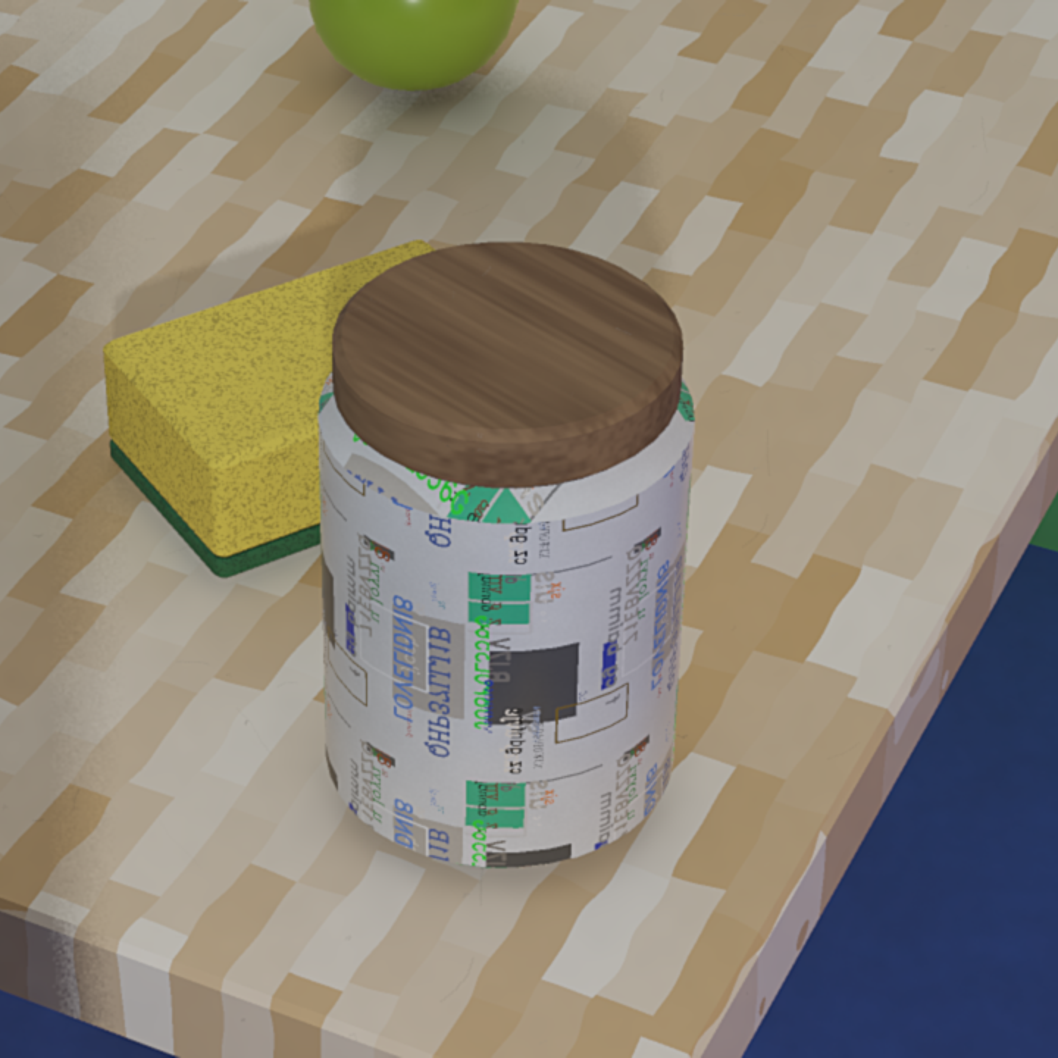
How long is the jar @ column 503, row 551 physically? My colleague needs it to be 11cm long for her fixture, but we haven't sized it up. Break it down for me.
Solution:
Depth ≈ 72.9 cm
Endpoints: (506, 241), (506, 867)
Span in the image = 867 - 241 = 626 px
Focal length ≈ 3340 px
Real span = depth · span in the image / focal length = 72.9 · 626 / 3340 = 13.7 cm
